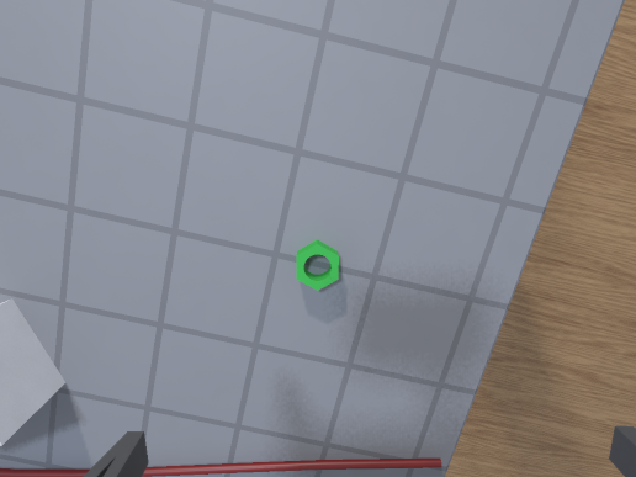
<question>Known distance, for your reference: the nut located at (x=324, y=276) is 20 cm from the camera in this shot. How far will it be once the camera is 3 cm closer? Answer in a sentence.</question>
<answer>That comes to 17 cm.</answer>
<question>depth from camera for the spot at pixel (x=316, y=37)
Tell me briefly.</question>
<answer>Depth: 18.6 cm.</answer>
